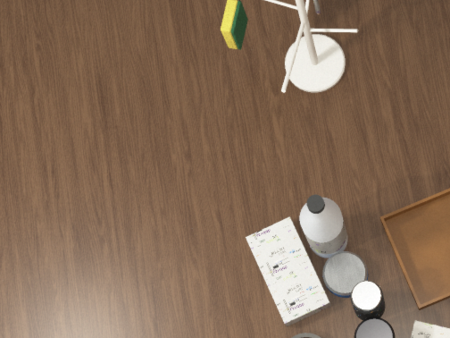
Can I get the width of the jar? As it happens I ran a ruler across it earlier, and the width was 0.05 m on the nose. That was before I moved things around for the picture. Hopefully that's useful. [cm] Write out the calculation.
Physical size ≈ 5.0 cm (your figure)
Answer: 5.0 cm
